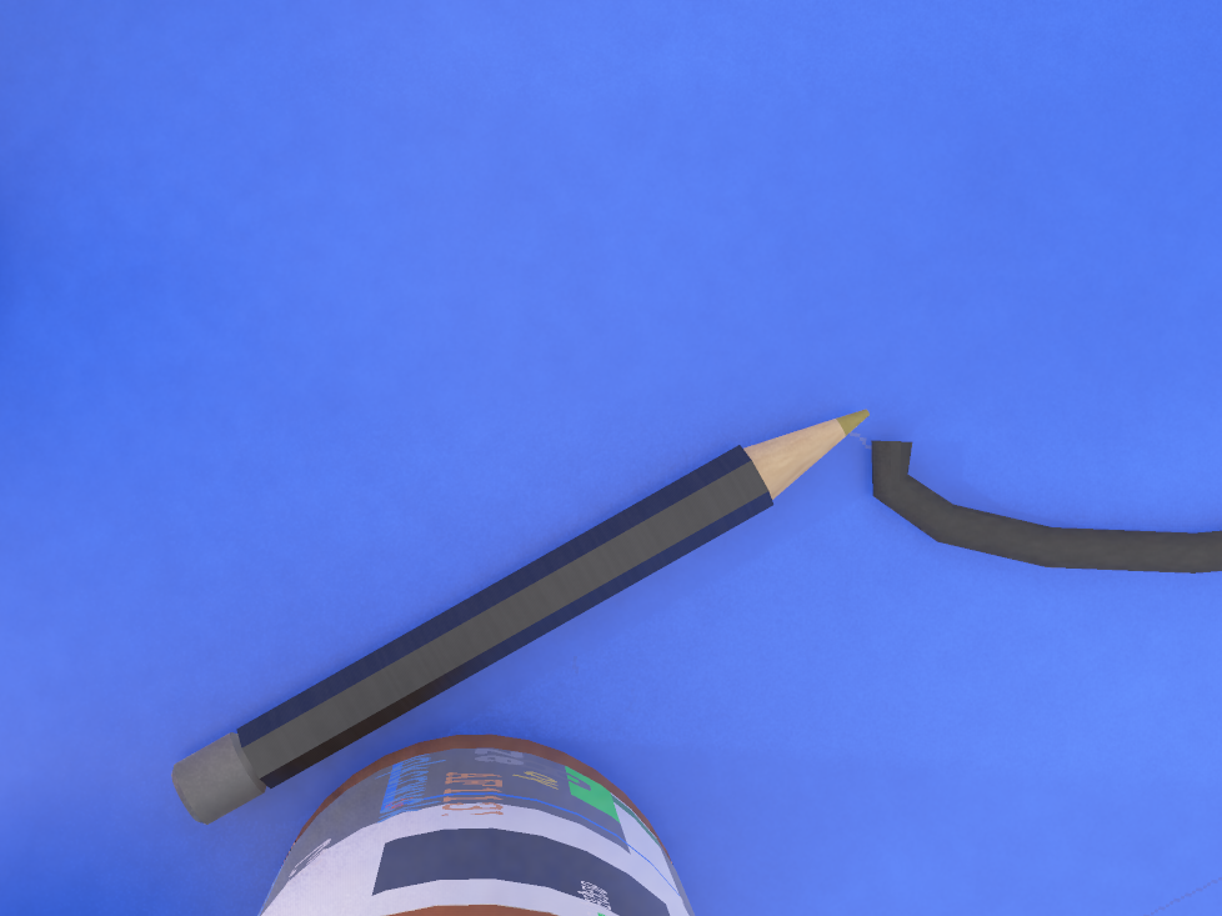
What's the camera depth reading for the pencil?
About 331 mm.
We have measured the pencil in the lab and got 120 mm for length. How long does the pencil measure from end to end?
120 mm.
